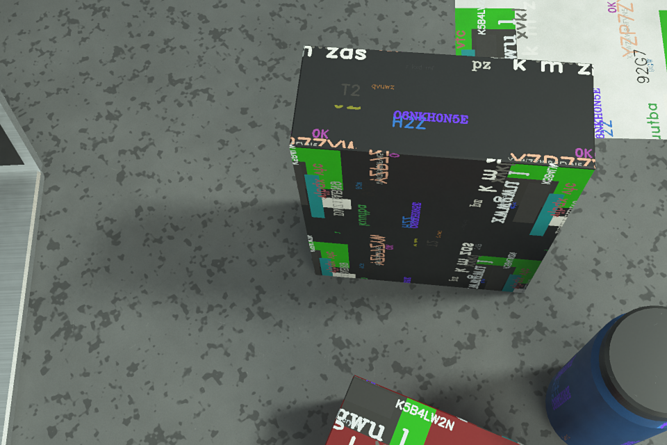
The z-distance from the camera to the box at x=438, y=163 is 40.6 cm.
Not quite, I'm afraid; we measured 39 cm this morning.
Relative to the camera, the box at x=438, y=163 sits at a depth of 39 cm.
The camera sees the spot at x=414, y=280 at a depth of 55.7 cm.
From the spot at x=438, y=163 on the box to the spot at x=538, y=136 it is 5 cm.
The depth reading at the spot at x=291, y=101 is 62.7 cm.
